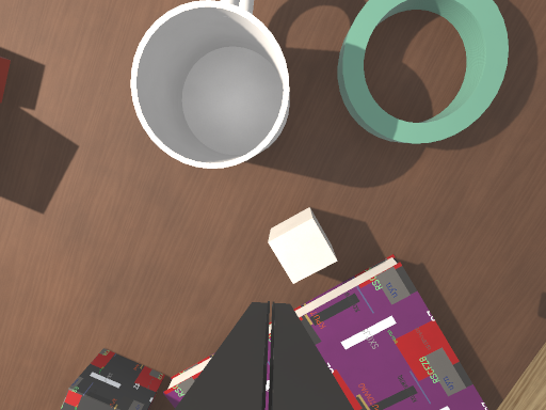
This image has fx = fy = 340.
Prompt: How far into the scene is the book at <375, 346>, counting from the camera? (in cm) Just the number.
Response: 26.2

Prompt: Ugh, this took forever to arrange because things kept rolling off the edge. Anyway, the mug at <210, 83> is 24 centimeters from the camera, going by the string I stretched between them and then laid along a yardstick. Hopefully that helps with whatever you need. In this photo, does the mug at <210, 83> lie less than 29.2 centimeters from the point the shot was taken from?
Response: Yes

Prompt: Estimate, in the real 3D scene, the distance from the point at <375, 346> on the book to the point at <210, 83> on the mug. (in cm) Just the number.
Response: 23.3

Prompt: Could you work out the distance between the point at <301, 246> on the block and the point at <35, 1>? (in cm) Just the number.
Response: 25.5

